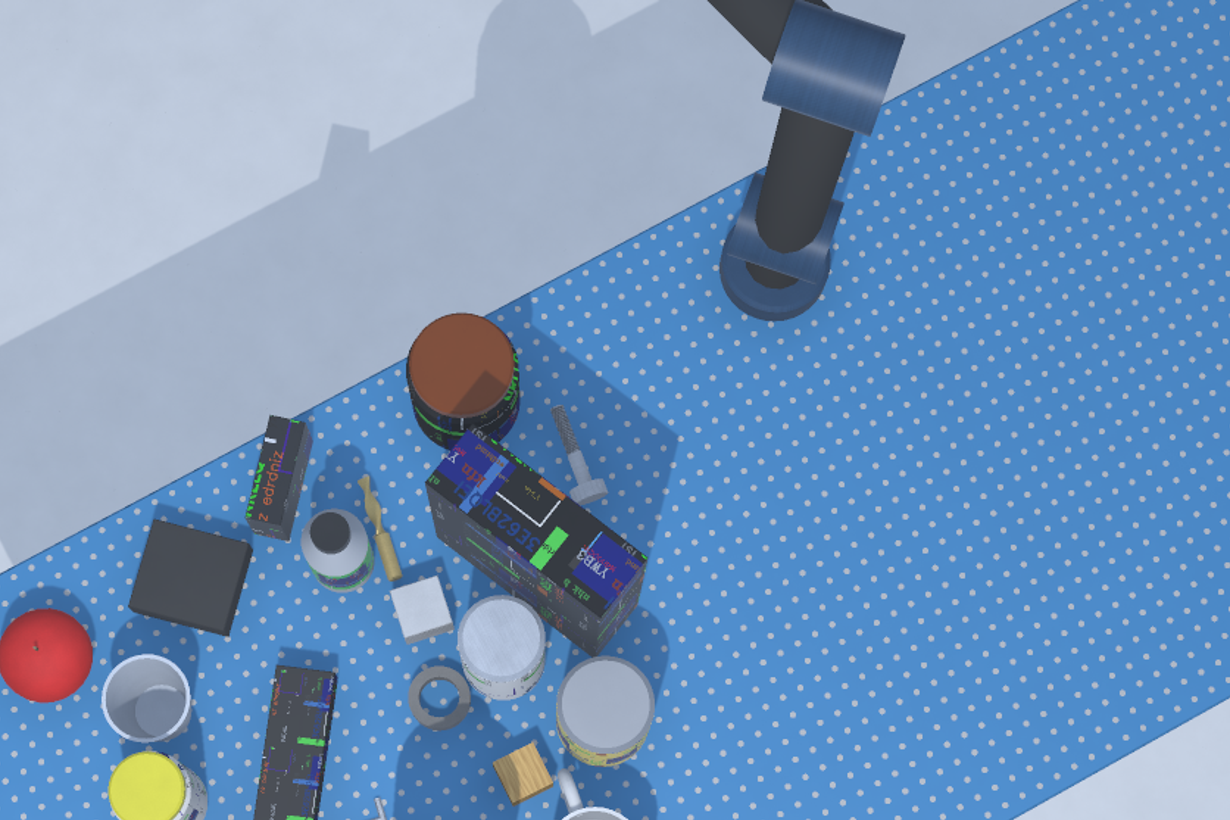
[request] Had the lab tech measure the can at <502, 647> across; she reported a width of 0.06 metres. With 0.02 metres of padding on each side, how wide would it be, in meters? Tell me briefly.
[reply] That would be 0.1 metres.
